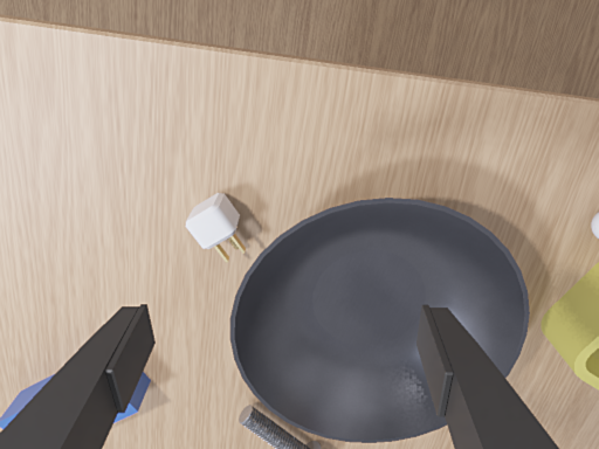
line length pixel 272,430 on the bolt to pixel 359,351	9.5 centimetres
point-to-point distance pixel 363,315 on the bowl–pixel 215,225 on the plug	12.9 centimetres
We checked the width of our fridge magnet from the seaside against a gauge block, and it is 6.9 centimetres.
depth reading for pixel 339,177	28.7 centimetres
